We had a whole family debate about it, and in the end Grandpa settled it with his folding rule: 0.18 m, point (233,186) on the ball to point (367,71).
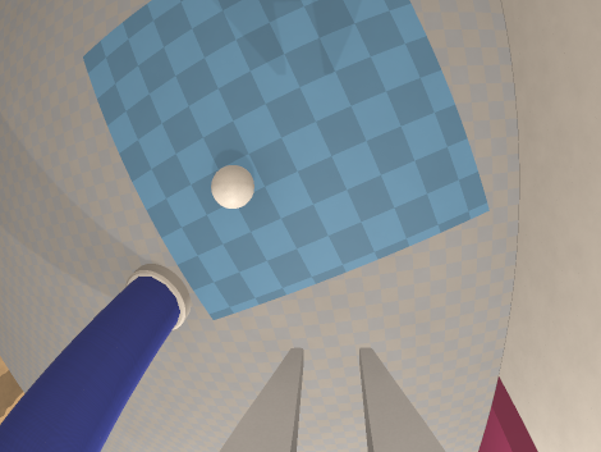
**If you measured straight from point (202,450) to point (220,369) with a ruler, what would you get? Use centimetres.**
Measured point to point, point (202,450) and point (220,369) are 29.4 cm apart.

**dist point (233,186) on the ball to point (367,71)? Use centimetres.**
The distance from point (233,186) on the ball to point (367,71) is 18 cm.

